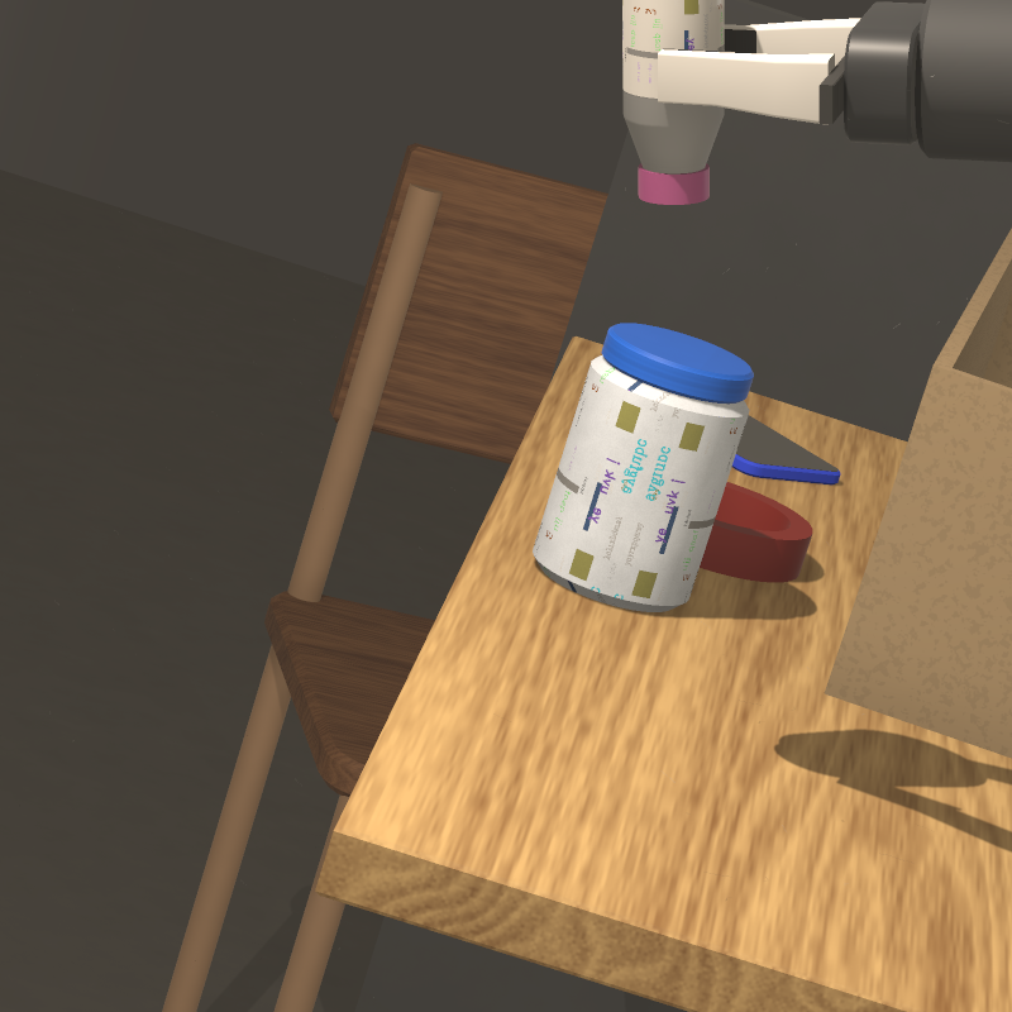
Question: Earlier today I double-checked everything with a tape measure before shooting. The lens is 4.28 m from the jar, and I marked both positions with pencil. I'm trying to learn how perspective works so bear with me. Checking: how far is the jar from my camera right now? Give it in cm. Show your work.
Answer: Depth = 428.0 cm (your figure)
Answer: 428.0 cm
